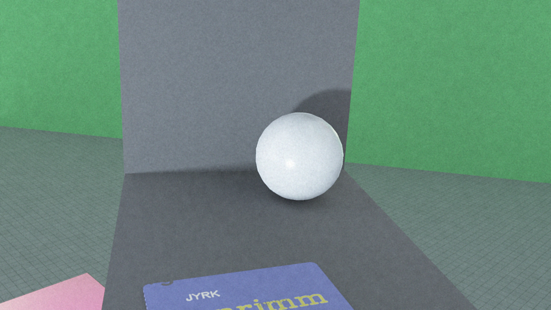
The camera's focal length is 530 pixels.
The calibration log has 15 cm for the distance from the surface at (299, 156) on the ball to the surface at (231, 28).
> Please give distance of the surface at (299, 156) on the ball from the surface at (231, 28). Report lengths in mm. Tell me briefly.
Straight line: 150 mm.
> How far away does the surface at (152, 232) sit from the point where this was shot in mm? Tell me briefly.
Depth: 409 mm.
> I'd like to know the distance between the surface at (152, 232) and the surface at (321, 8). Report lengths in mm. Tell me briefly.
Straight line: 267 mm.
